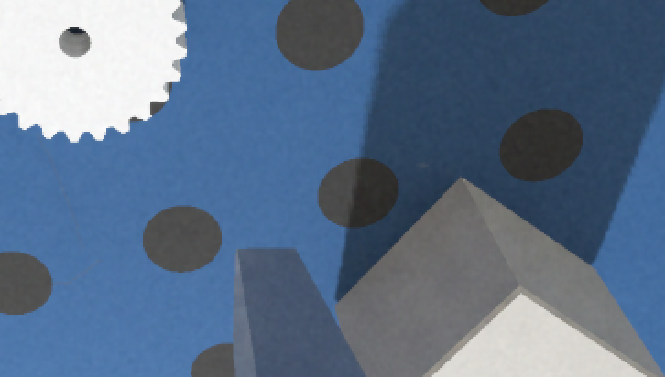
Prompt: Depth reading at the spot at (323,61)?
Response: The camera depth at the spot at (323,61) is 219 mm.

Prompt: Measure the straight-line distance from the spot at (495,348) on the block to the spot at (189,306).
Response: Straight-line distance, the spot at (495,348) on the block to the spot at (189,306): 72 mm.

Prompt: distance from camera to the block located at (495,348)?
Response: The block located at (495,348) has a depth from the camera of 209 mm.

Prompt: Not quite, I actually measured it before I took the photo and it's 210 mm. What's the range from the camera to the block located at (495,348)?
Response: The block located at (495,348) is at a depth of 210 mm.

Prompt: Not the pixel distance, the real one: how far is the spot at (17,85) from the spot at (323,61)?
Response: As the crow flies, the spot at (17,85) to the spot at (323,61) is 61 mm.

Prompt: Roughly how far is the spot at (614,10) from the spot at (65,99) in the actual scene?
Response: A string stretched from the spot at (614,10) to the spot at (65,99) would measure 110 mm.

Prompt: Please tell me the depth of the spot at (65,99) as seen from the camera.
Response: In camera coordinates, the spot at (65,99) has a depth of 202 mm.

